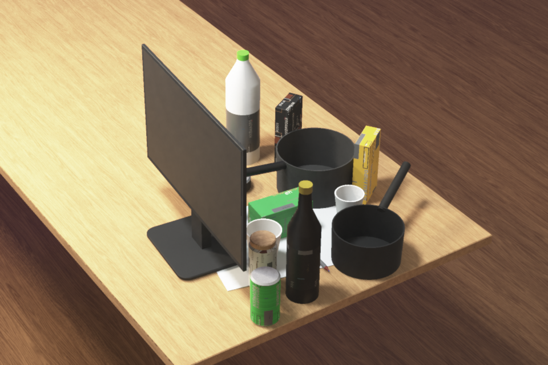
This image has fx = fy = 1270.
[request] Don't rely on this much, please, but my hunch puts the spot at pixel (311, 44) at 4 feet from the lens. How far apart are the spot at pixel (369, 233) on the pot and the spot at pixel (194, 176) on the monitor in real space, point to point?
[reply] 1.5 feet
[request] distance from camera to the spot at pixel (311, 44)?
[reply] 17 feet
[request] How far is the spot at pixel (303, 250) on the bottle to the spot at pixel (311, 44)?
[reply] 8.3 feet
